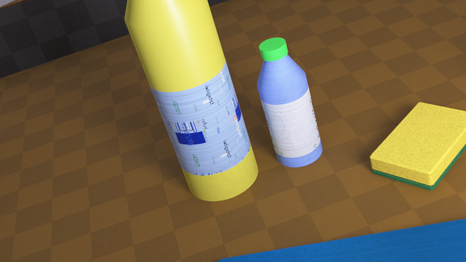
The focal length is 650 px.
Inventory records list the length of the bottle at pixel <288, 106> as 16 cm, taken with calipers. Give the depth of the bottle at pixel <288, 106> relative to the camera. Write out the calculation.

True size = 16.0 cm, as given
Opposite edges: (270, 38), (302, 166)
Apparent size = √((302 − 270)² + (166 − 38)²) = 132 px
Distance from the camera = focal length × true size ÷ apparent size = 650 × 16.0 ÷ 132 = 78.8 cm
